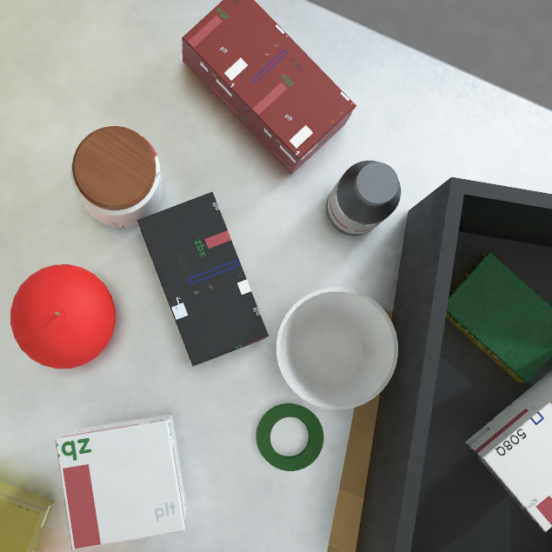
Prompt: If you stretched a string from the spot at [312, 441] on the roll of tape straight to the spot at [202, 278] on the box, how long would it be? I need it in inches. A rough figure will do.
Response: 6 inches

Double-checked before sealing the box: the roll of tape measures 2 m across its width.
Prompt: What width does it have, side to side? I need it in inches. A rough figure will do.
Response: That 2 m doesn't fit this picture. I'd estimate 2 inches.

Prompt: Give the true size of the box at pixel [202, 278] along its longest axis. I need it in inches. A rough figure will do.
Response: 5 inches

